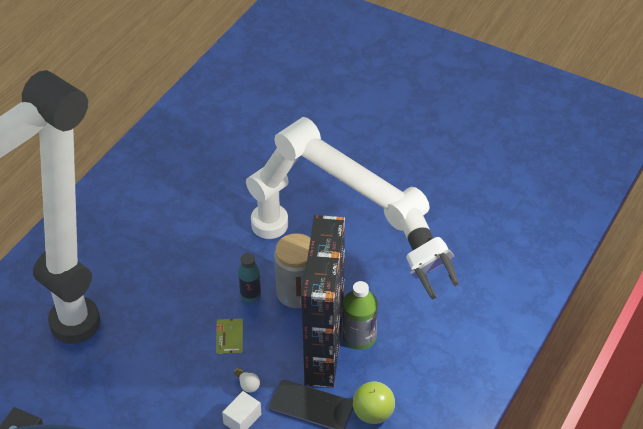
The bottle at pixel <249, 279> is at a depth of 2.5 m.
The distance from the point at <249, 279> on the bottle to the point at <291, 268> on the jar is 0.1 m.
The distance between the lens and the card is 2.5 m.
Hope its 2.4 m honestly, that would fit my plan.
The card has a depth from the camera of 2.5 m.
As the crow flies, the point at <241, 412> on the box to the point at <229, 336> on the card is 0.2 m.
